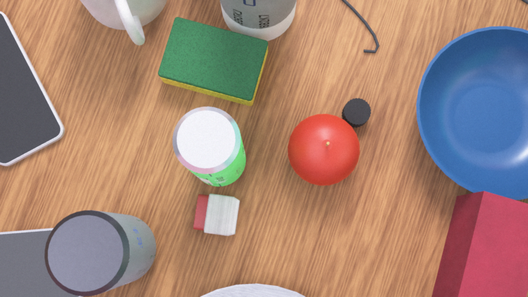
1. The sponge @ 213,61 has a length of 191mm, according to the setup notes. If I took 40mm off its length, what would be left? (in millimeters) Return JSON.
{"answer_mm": 151}
